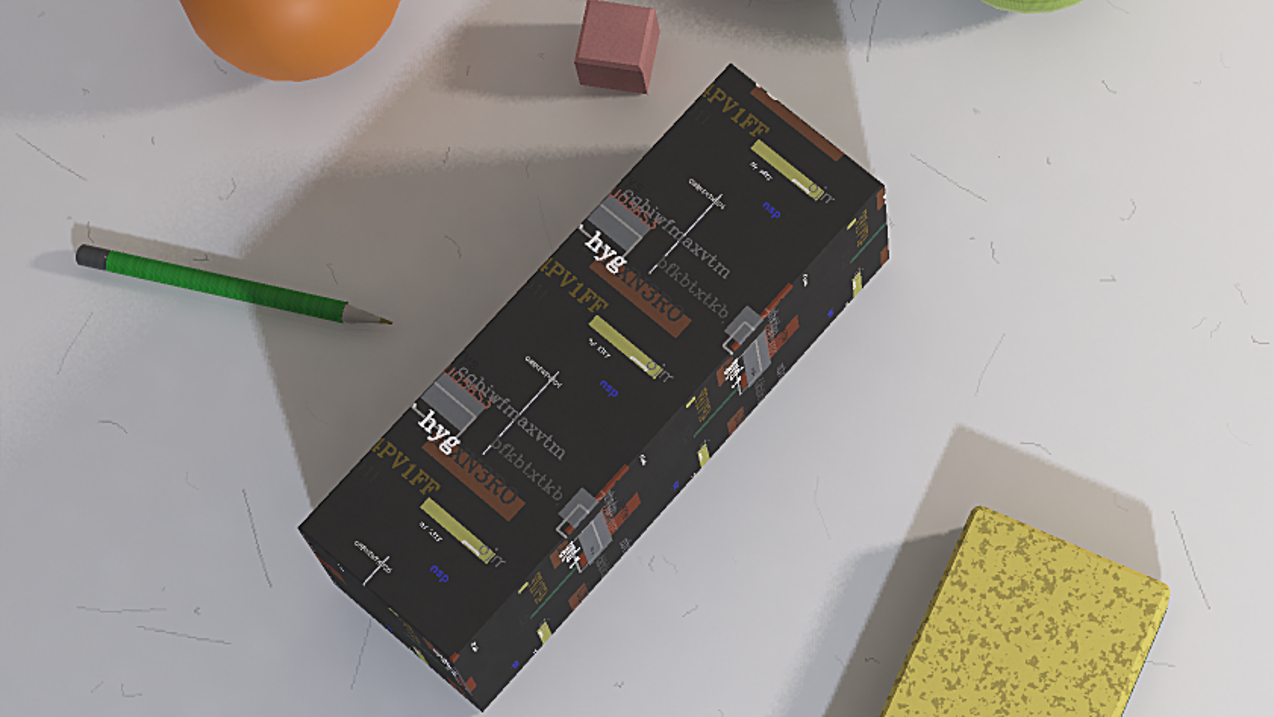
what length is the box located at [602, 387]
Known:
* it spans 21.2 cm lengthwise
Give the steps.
Actual span = 21.2 cm (your figure)
So the length is 21.2 cm.
